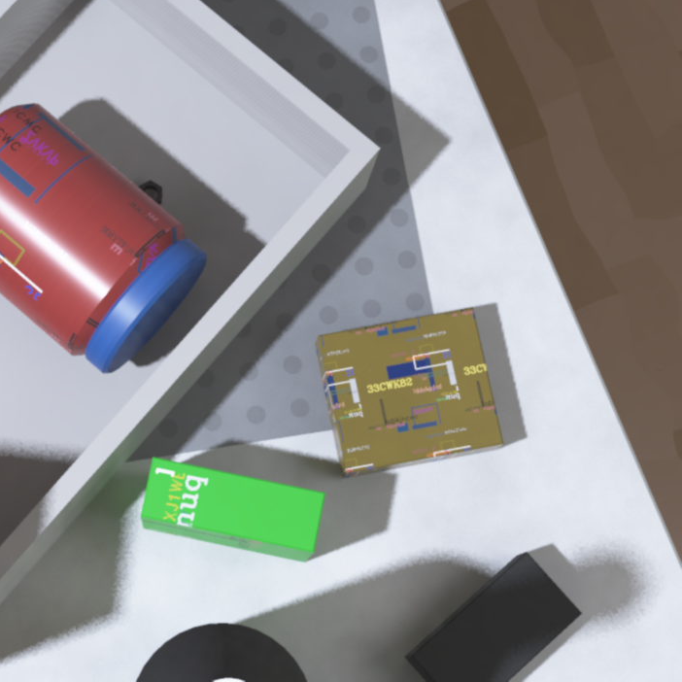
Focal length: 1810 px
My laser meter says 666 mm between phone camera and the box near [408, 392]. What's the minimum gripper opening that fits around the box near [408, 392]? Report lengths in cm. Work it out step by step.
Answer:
Distance ≈ 66.6 cm (from the question)
Opposite edges: (327, 407), (488, 377)
Span in pixels = √((488 - 327)² + (407 - 377)²) = 164 px
Real span = distance · span in pixels / focal length = 66.6 · 164 / 1810 = 6.0 cm
